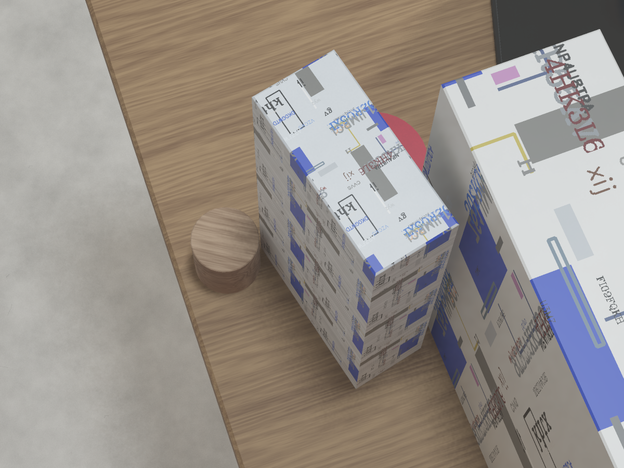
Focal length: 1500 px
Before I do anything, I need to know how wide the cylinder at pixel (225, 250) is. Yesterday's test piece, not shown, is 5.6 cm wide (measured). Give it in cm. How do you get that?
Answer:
Depth ≈ 70.4 cm
Edge pixels: (193, 257), (259, 243)
Size in the image = √((259 − 193)² + (257 − 243)²) = 67 px
True size = depth × size in the image / focal length = 70.4 × 67 / 1500 = 3.1 cm
